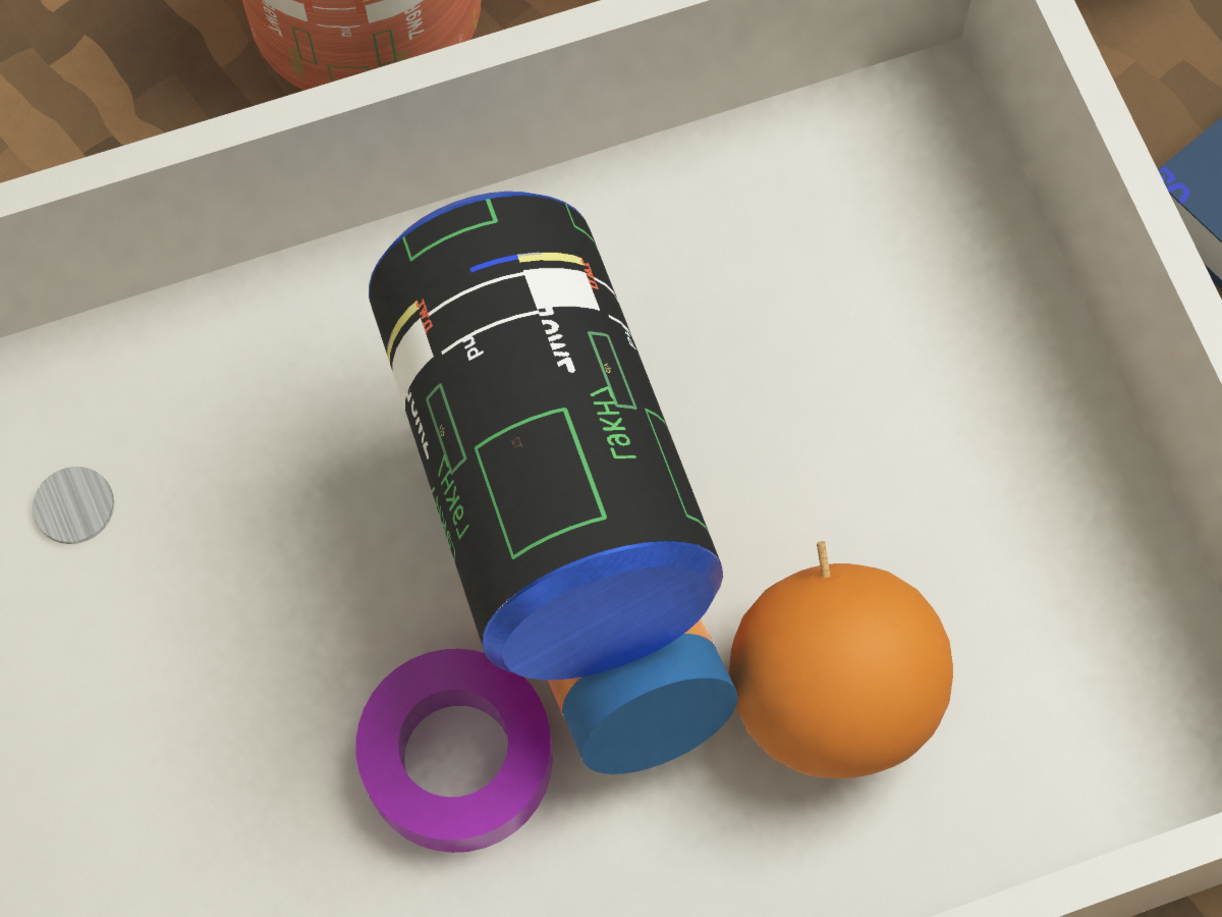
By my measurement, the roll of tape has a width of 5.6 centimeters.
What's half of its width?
That would be 2.8 centimeters.
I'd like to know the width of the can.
6.4 centimeters
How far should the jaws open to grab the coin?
2.5 centimeters
